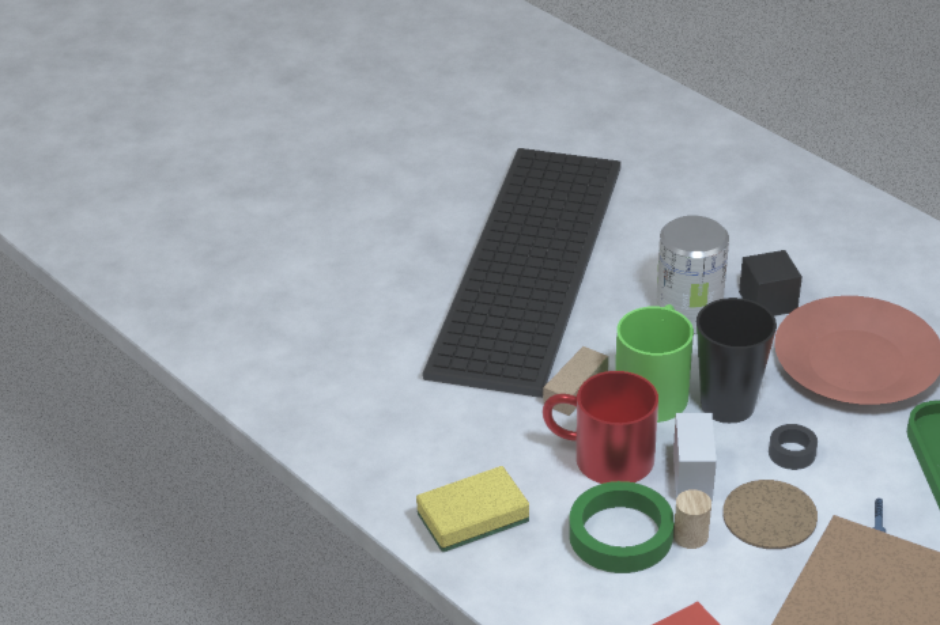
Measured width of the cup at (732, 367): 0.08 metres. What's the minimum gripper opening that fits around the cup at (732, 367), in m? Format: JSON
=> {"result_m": 0.08}
